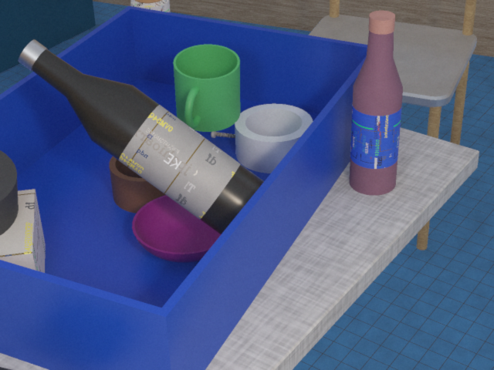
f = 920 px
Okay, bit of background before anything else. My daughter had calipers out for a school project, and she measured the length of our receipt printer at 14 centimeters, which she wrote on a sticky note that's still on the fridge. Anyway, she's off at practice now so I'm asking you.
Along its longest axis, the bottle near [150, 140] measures 29 centimeters.
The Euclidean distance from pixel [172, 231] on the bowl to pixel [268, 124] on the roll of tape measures 25 centimeters.
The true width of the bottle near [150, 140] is 7 centimeters.
